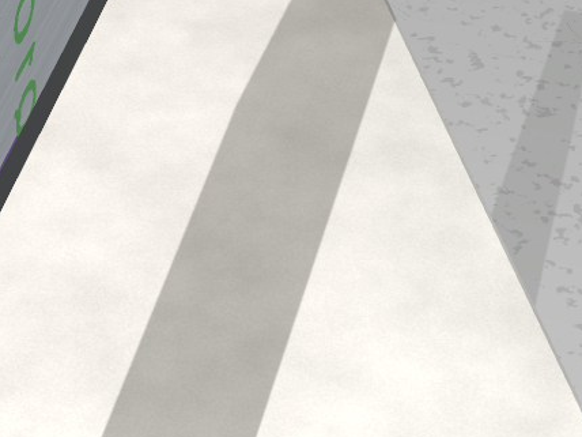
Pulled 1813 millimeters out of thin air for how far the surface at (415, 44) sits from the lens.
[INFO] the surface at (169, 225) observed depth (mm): 664
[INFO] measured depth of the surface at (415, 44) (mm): 1778
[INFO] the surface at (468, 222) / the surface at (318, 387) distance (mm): 85
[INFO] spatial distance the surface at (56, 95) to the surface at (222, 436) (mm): 160
